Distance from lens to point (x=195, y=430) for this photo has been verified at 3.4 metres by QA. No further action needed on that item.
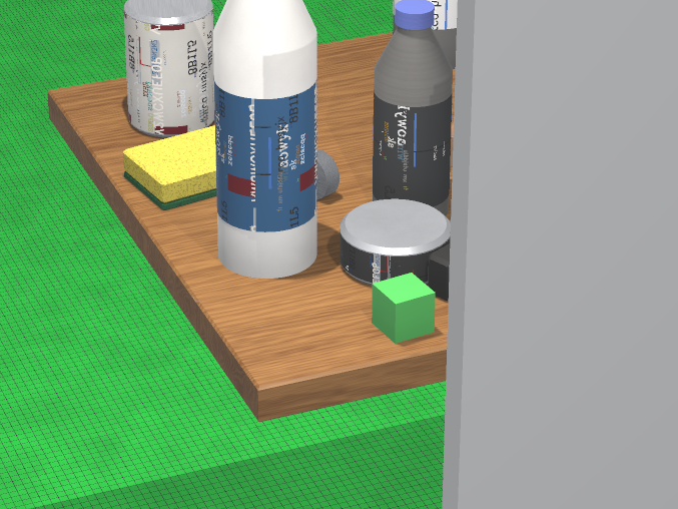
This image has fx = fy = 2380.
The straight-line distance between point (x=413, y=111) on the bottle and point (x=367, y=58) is 0.41 metres.
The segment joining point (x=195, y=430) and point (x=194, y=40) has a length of 1.05 metres.
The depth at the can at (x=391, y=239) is 2.23 metres.
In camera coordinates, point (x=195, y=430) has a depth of 3.4 metres.
